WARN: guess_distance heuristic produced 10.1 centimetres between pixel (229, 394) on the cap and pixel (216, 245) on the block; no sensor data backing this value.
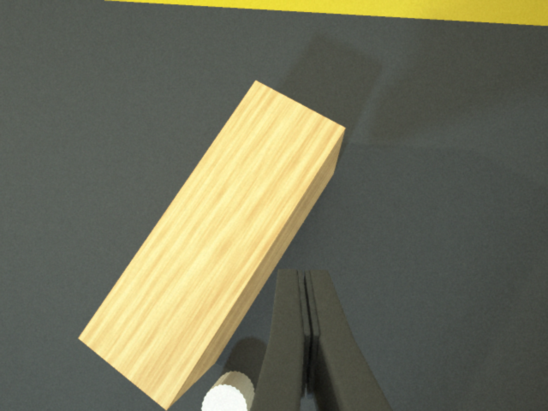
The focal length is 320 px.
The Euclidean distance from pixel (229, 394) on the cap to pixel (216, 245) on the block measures 8.9 centimetres.
